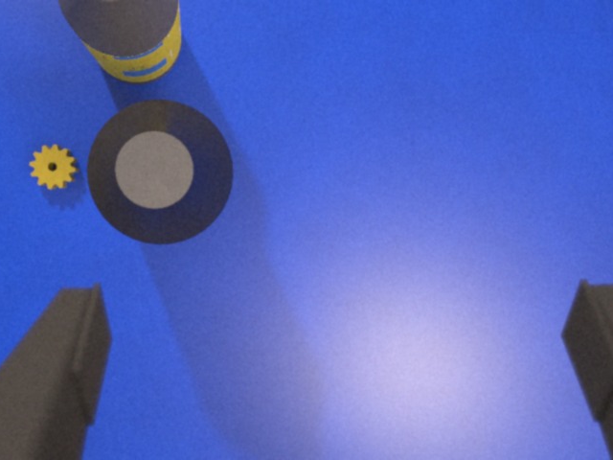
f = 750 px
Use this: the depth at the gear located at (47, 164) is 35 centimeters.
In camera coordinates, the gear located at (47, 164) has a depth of 35 centimeters.
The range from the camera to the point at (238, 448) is 38 centimeters.
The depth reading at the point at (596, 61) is 40 centimeters.
